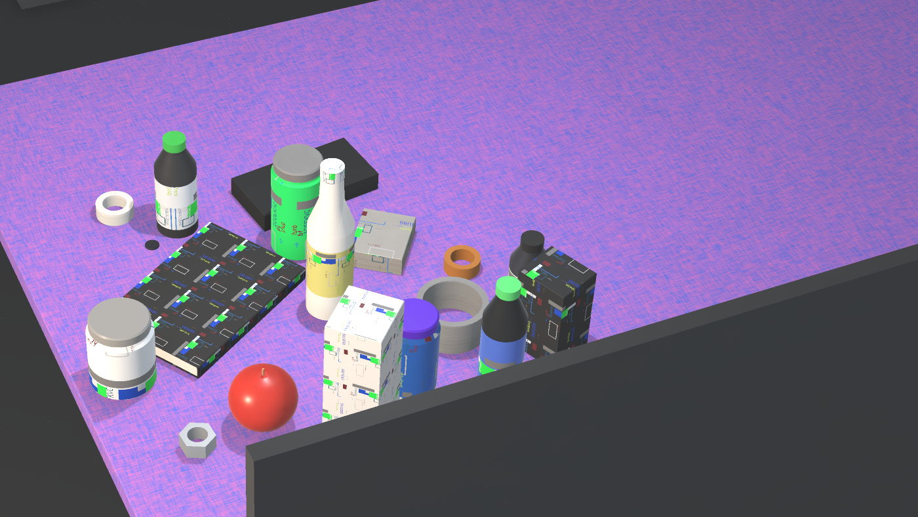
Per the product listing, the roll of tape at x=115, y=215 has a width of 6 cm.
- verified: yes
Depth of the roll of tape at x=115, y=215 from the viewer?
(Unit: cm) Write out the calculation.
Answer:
Physical size ~ 6.0 cm (from the question)
Edges: (96, 208), (133, 208)
Apparent size = 133 - 96 = 37 px
Focal length ~ 2090 px
Distance from the camera = focal length * physical size / apparent size = 2090 * 6.0 / 37 = 338.9 cm
